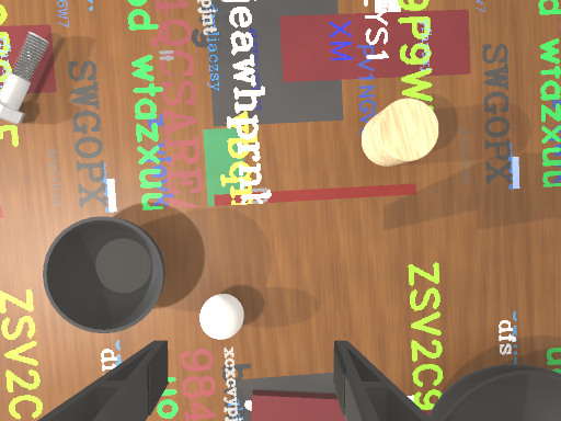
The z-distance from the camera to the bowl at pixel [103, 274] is 30 cm.
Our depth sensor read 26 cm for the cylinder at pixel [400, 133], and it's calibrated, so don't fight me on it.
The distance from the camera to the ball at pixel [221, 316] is 27 cm.
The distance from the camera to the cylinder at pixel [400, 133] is 26 cm.
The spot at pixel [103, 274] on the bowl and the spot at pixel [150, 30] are 23 cm apart.
